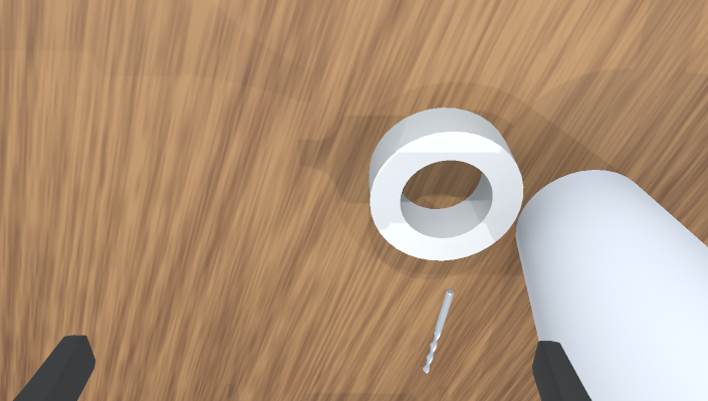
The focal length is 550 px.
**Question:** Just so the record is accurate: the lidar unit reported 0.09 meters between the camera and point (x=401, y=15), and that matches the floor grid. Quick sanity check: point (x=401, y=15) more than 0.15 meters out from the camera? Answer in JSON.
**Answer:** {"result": false}

